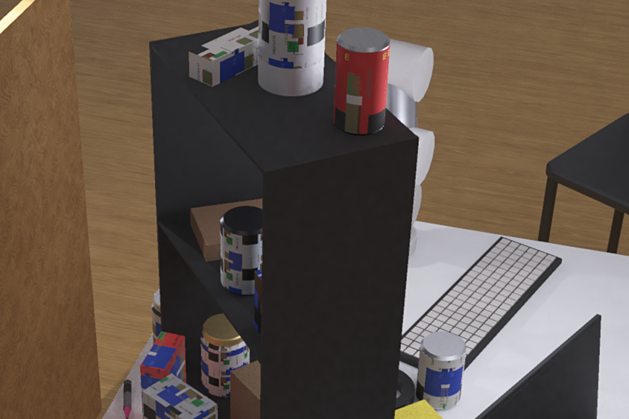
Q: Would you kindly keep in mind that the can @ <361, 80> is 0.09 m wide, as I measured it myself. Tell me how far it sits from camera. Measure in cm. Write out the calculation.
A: Actual size = 9.0 cm (as stated)
Edges: (335, 79), (387, 83)
Size in pixels = sqrt((387 - 335)**2 + (83 - 79)**2) = 52 px
Focal length ~ 1360 px
Depth = focal length * actual size / size in pixels = 1360 * 9.0 / 52 = 235.4 cm
